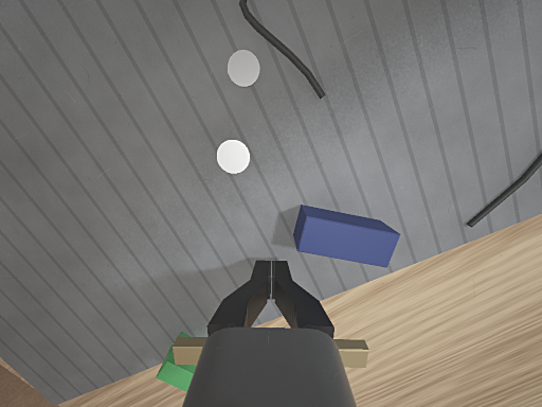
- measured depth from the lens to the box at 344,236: 135 millimeters
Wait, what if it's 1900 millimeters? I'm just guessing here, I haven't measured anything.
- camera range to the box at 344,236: 135 millimeters
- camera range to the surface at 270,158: 149 millimeters
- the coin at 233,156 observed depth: 147 millimeters
